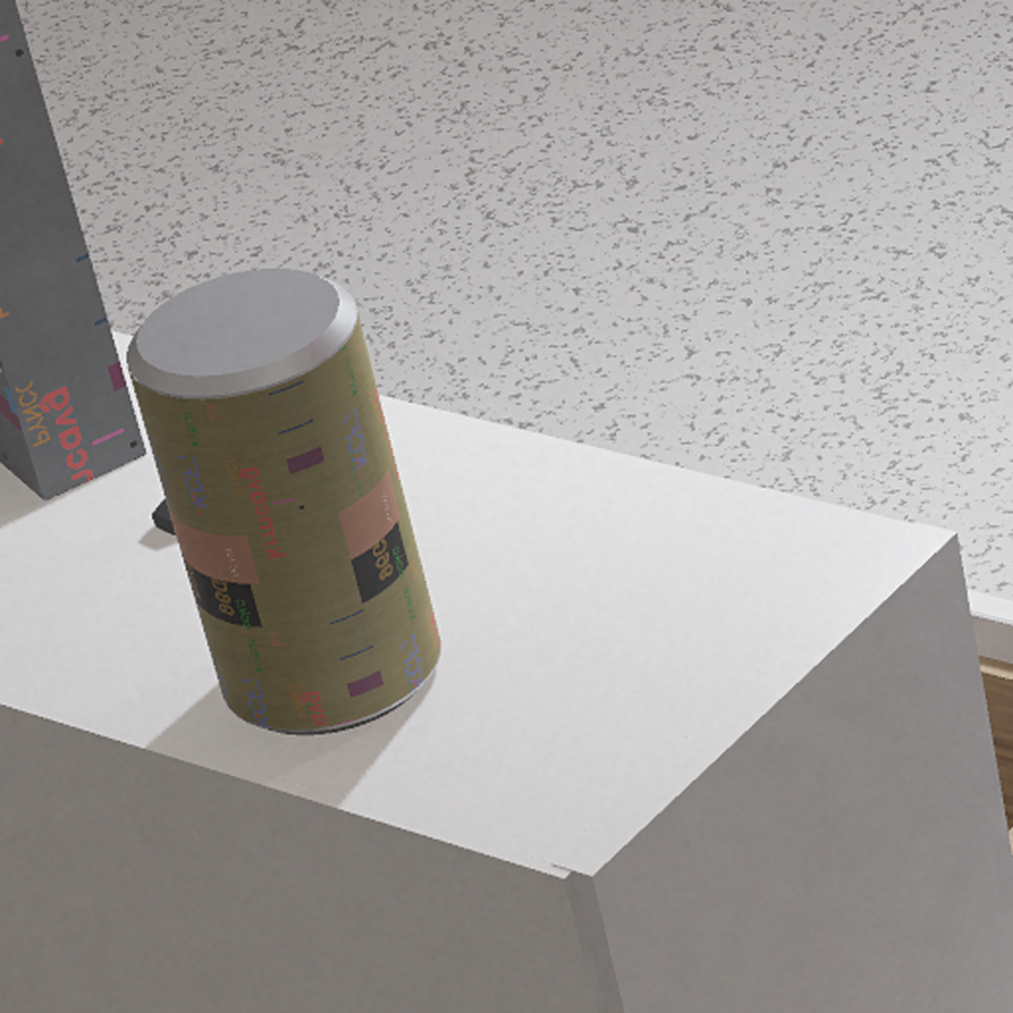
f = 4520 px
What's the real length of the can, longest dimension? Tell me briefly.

Roughly 0.4 feet.

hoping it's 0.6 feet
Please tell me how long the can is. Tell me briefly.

It's about 0.4 feet long.

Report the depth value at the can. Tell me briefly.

The can sits about 4.1 feet away.

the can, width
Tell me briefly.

0.2 feet or so.

